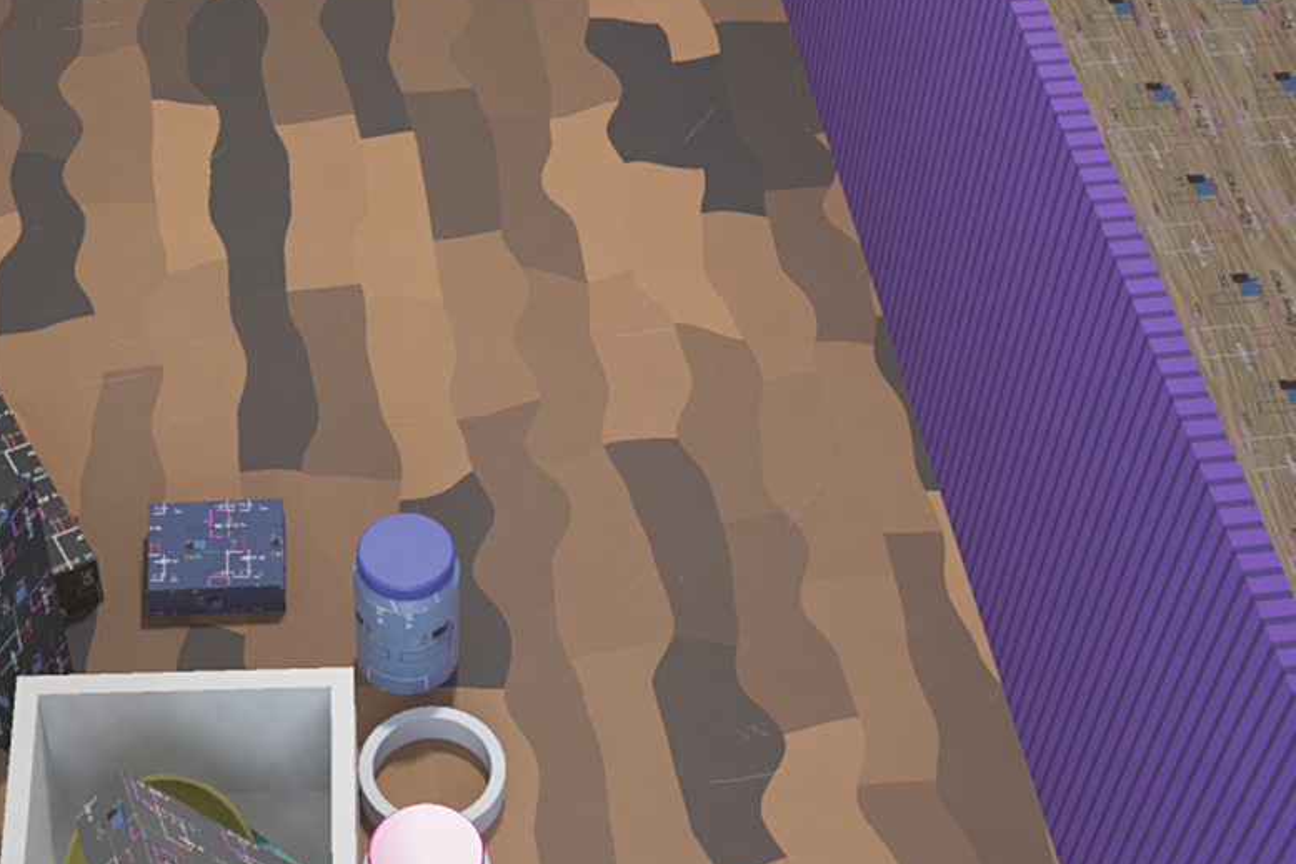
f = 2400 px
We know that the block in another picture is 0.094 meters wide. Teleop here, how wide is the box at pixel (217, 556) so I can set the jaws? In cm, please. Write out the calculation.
Distance ≈ 160.0 cm
Endpoints: (149, 559), (286, 554)
Apparent span = √((286 − 149)² + (559 − 554)²) = 137 px
True span = distance × apparent span ÷ focal length = 160.0 × 137 ÷ 2400 = 9.1 cm
